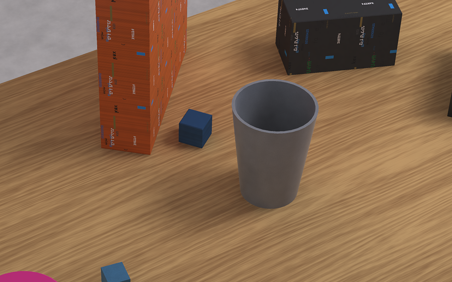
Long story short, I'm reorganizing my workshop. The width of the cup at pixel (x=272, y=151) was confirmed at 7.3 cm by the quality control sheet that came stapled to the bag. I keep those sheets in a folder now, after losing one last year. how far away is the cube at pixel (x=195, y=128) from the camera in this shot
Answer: 129.1 cm
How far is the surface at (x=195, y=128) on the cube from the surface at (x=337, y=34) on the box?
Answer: 20.9 cm
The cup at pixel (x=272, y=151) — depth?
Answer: 117.8 cm
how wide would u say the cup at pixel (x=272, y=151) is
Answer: 7.3 cm
